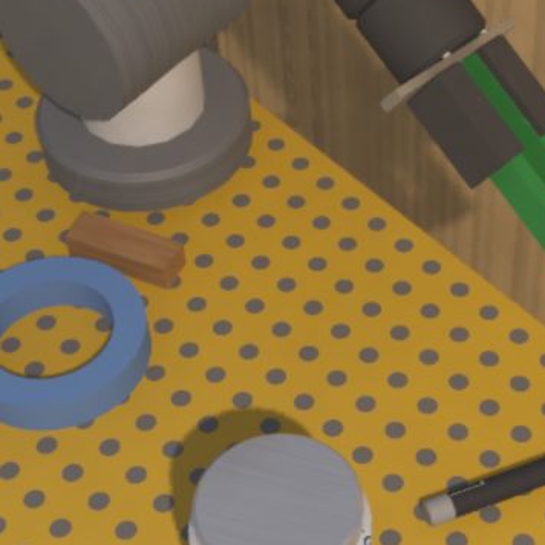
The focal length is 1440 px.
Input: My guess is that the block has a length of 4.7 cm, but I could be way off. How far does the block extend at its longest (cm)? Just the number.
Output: 7.6
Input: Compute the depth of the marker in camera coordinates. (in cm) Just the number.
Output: 79.5
